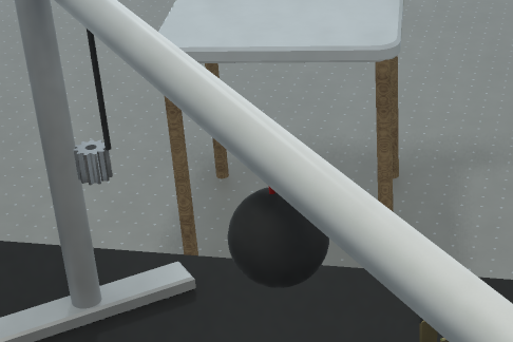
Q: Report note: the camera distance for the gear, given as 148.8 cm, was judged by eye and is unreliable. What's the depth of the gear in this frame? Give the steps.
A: Physical span ≈ 2.0 cm
Opposite edges: (76, 165), (110, 159)
Span in the image = √((110 − 76)² + (165 − 159)²) = 35 px
Focal length ≈ 1160 px
Depth = focal length × physical span ÷ span in the image = 1160 × 2.0 ÷ 35 = 66.3 cm
